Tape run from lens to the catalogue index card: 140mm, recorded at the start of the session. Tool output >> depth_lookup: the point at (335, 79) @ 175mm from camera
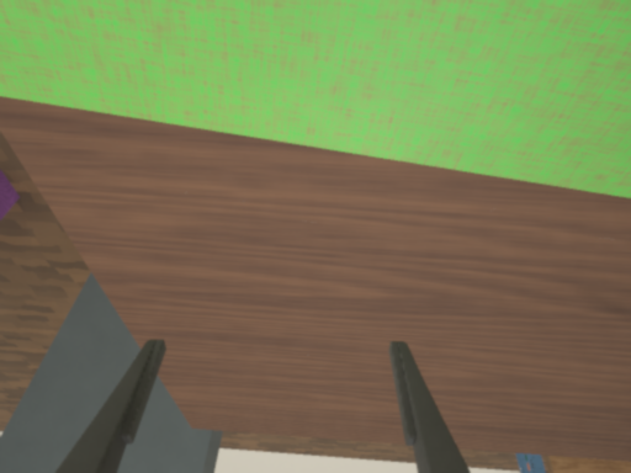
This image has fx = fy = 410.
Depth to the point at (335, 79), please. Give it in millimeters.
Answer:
That's given as 175mm.
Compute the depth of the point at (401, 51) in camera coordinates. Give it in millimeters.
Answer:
It's 164mm away.
